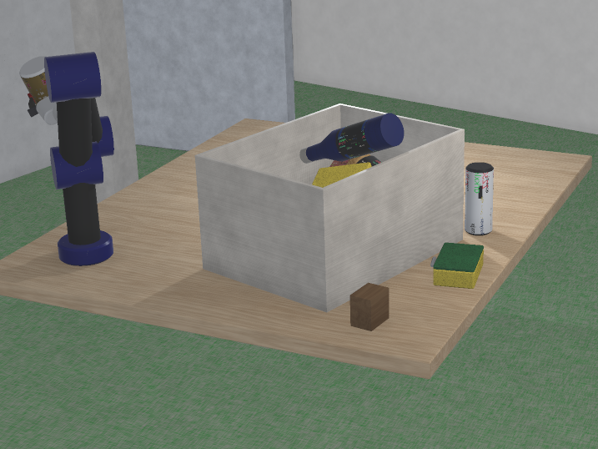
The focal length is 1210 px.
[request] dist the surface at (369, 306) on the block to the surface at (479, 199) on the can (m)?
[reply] ~0.45 meters.
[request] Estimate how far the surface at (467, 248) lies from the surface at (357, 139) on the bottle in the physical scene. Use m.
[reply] ~0.28 meters.
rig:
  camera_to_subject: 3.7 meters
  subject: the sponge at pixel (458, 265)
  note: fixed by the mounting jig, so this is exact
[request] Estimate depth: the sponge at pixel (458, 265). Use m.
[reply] 3.7 meters.
